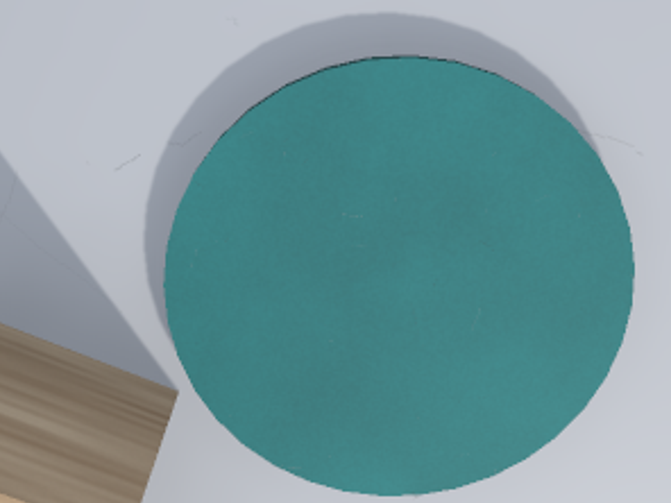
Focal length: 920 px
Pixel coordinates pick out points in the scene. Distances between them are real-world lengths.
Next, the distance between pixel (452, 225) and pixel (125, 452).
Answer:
Roughly 7.2 centimetres in a straight line.
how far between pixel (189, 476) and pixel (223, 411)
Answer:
Approximately 2 centimetres.
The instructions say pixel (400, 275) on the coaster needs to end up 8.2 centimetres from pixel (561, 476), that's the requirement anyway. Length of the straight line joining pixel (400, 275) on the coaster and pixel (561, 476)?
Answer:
Roughly 5.8 centimetres in a straight line.
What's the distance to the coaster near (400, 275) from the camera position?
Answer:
Close to 17.5 centimetres.
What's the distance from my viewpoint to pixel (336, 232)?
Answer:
Maybe 17.3 centimetres.
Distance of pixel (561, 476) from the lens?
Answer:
The camera is 19.4 centimetres from pixel (561, 476).
